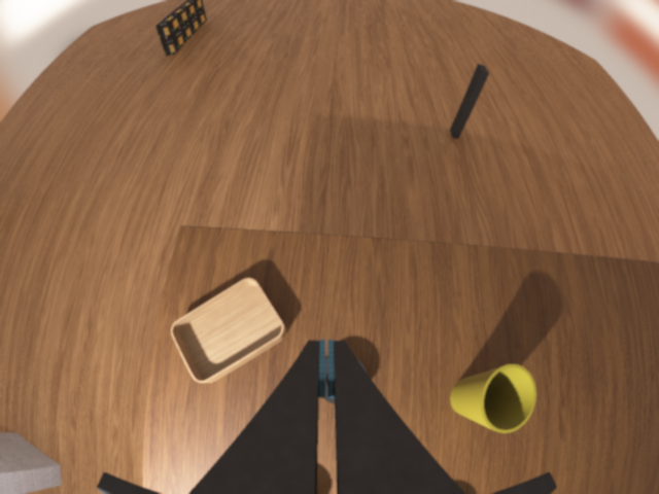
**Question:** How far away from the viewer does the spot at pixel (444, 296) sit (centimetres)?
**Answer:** 34.5

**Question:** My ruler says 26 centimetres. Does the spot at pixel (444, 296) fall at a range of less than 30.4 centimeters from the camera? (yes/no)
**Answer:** Yes.

